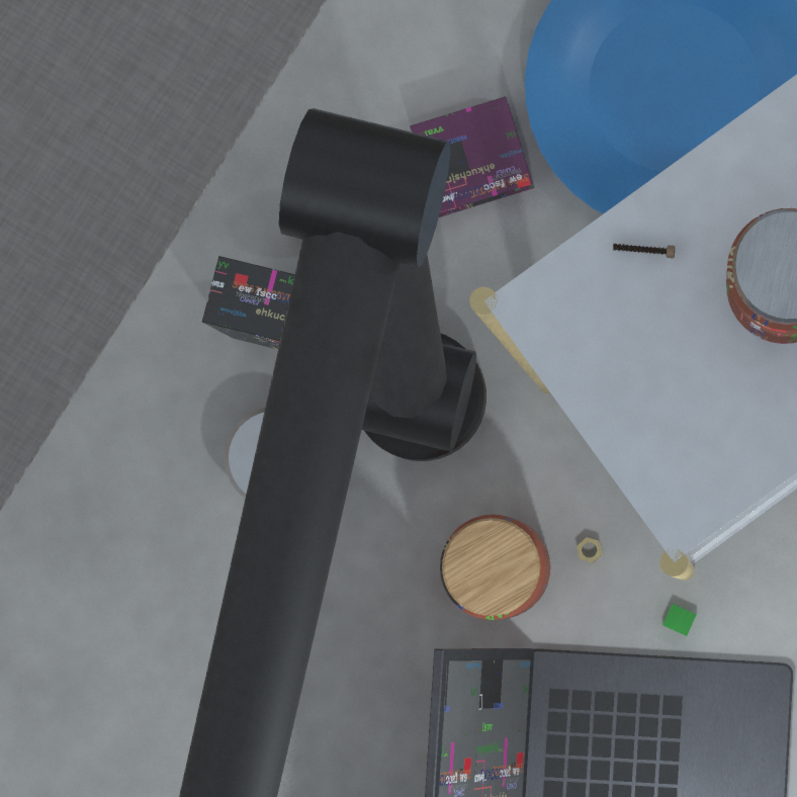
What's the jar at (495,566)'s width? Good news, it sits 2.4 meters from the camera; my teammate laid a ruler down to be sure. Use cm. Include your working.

Depth ≈ 240.0 cm (given)
Edges: (440, 567), (549, 567)
Span in pixels = 549 - 440 = 109 px
Focal length ≈ 2920 px
Real span = depth × span in pixels / focal length = 240.0 × 109 / 2920 = 9.0 cm
